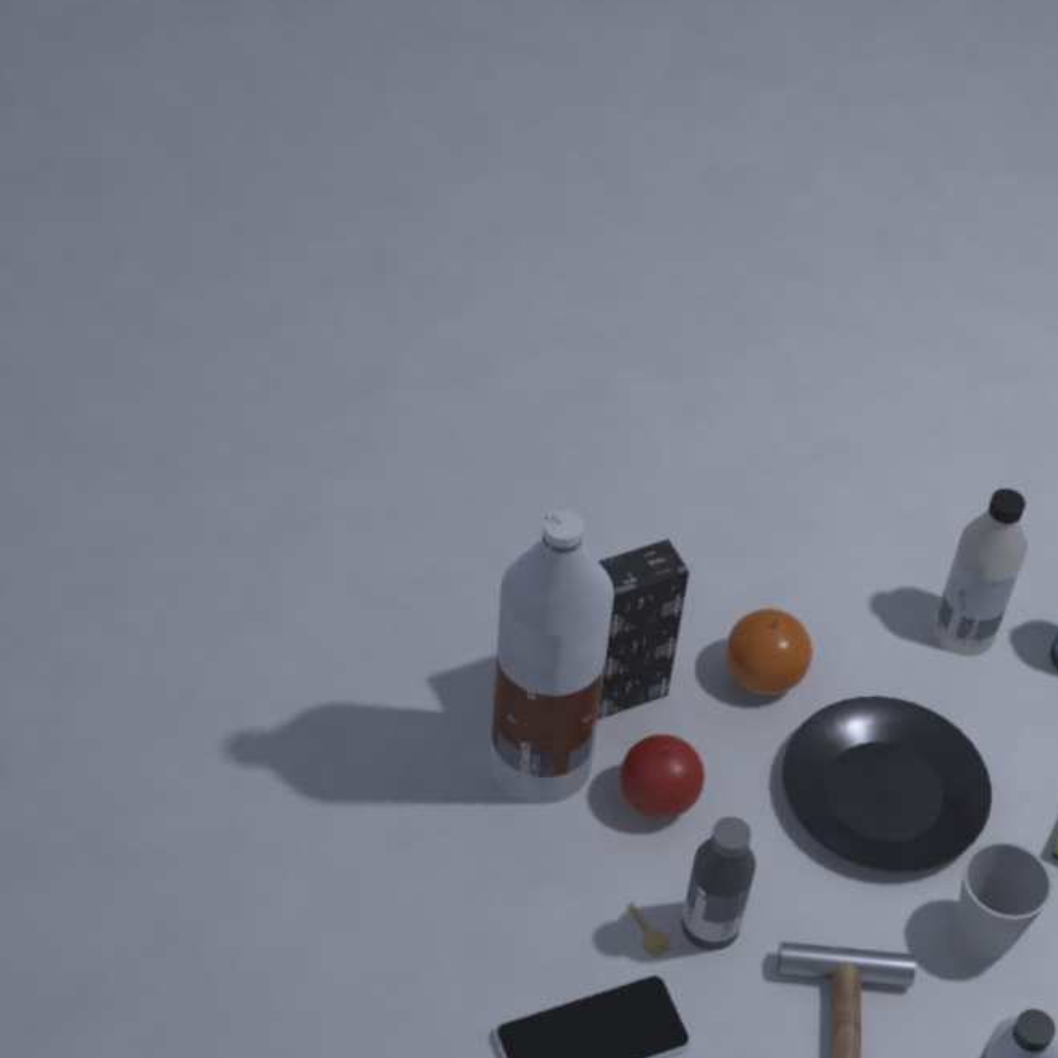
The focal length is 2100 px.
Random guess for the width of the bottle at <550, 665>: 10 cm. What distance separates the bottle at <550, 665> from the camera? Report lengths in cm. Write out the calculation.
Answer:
True size ≈ 8.4 cm
Endpoints: (498, 653), (604, 659)
Size in pixels = √((604 - 498)² + (659 - 653)²) = 106 px
Distance from the camera = focal length · true size / size in pixels = 2100 · 8.4 / 106 = 166.4 cm
